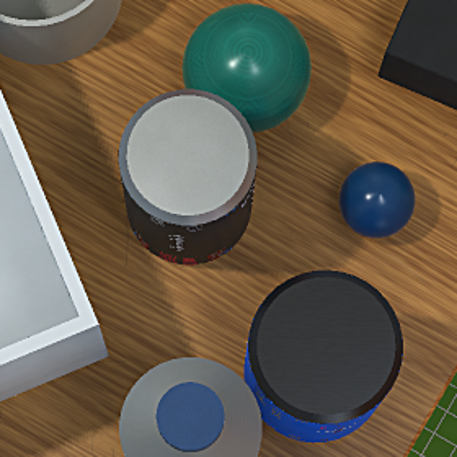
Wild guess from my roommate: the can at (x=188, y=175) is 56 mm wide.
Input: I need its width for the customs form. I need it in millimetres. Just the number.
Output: 63
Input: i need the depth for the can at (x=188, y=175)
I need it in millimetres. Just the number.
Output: 1069
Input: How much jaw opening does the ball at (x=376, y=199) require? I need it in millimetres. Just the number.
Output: 39
